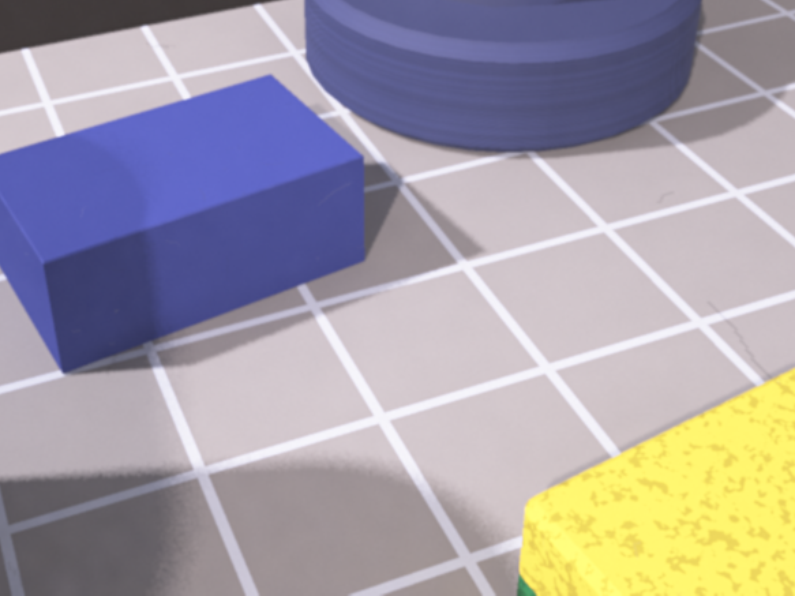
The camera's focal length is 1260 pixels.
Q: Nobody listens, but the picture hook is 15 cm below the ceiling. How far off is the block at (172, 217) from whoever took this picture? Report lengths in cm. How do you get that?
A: Real size ≈ 9.0 cm
Endpoints: (3, 271), (362, 166)
Apparent size = √((362 − 3)² + (271 − 166)²) = 374 px
Depth = focal length × real size / apparent size = 1260 × 9.0 / 374 = 30.3 cm
